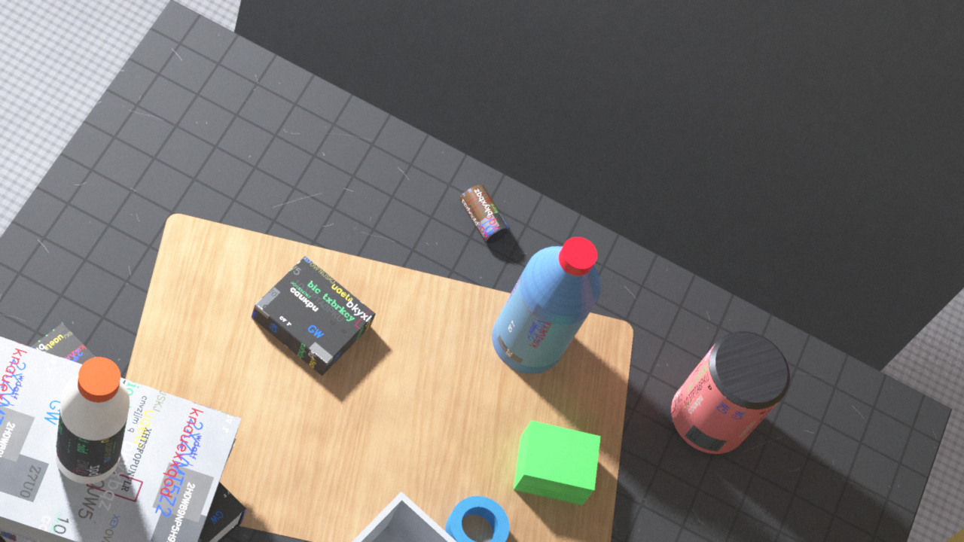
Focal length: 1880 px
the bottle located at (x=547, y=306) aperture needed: 0.07 m
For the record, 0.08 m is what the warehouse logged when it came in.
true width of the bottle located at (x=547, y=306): 0.08 m
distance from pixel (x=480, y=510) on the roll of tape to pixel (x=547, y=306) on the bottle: 0.22 m
